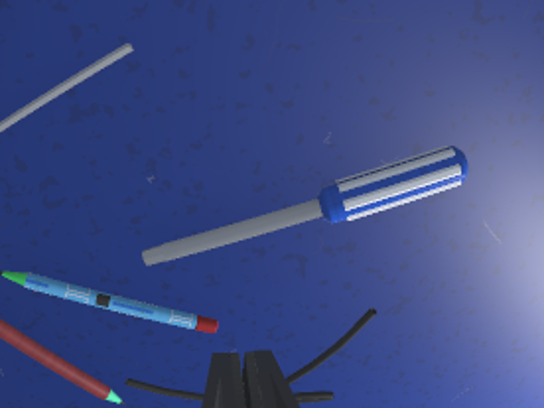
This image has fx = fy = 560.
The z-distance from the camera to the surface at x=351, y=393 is 363 mm.
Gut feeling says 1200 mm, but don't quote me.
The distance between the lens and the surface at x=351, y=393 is 363 mm.
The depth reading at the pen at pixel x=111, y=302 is 272 mm.
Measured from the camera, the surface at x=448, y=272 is 302 mm away.
